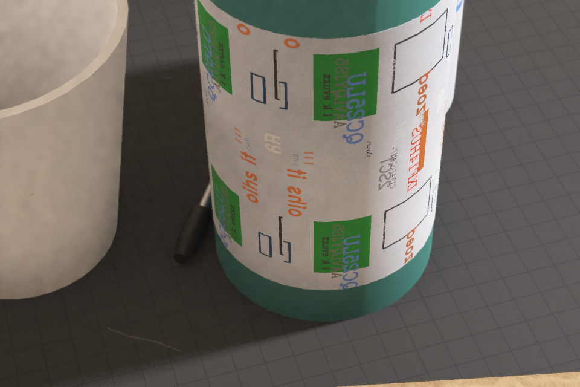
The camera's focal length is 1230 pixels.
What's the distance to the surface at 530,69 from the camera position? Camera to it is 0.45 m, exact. 0.45 m
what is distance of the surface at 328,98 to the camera 0.306 m
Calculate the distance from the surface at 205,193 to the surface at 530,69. 0.133 m
